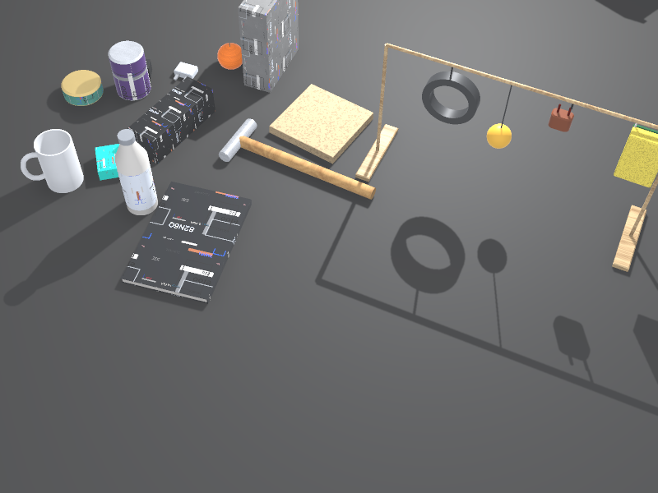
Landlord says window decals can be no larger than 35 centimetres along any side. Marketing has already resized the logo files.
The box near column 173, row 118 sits 176 centimetres from the camera.
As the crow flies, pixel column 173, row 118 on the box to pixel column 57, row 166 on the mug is 25 centimetres.
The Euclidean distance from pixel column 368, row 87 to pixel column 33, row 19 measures 82 centimetres.
